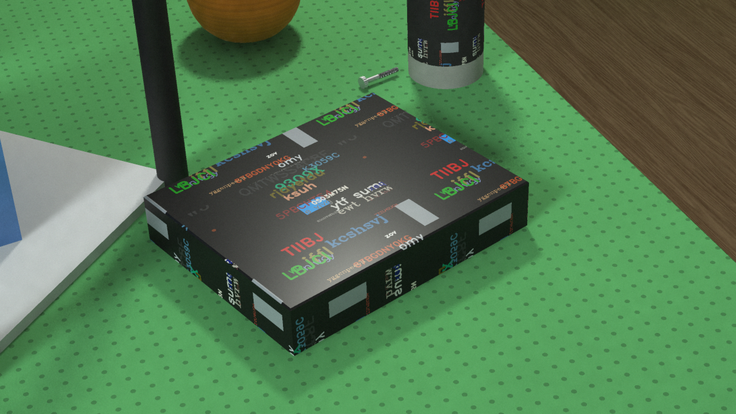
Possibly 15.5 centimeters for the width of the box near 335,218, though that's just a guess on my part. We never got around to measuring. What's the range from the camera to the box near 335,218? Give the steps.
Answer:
Real span ≈ 15.0 cm
Endpoints: (205, 284), (458, 142)
Apparent span = √((458 − 205)² + (284 − 142)²) = 290 px
Focal length ≈ 1380 px
Distance from the camera = focal length × real span ÷ apparent span = 1380 × 15.0 ÷ 290 = 71.4 cm
